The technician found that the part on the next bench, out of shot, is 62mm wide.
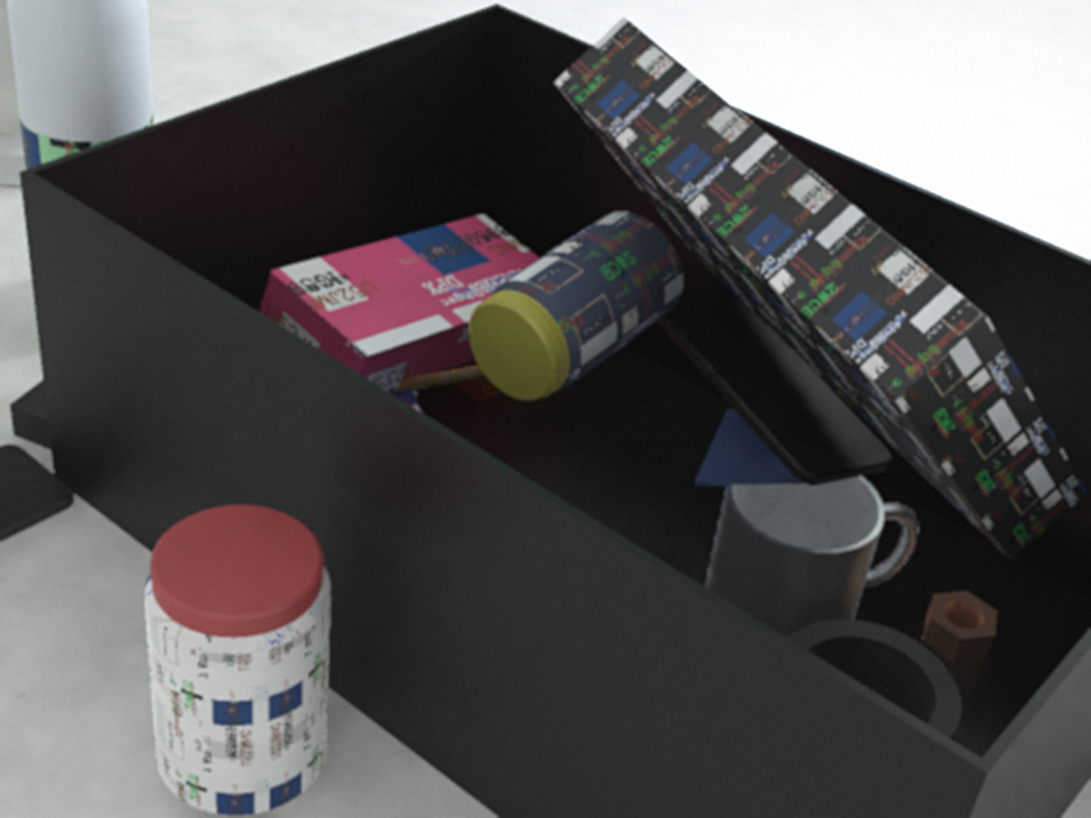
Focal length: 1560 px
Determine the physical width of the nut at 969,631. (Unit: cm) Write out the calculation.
Distance from the camera ≈ 93.1 cm
Opposite edges: (928, 616), (993, 638)
Size in pixels = sqrt((993 - 928)^2 + (638 - 616)^2) = 69 px
Real size = distance from the camera * size in pixels / focal length = 93.1 * 69 / 1560 = 4.1 cm
